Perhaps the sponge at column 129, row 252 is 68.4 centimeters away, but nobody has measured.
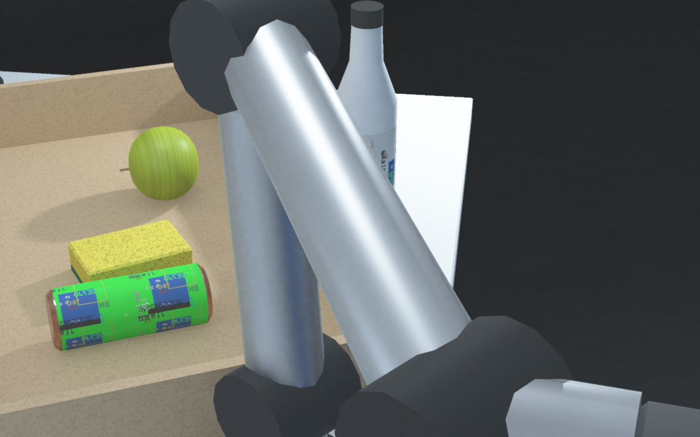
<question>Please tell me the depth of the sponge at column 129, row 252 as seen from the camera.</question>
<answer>Its depth is about 112.7 centimeters.</answer>
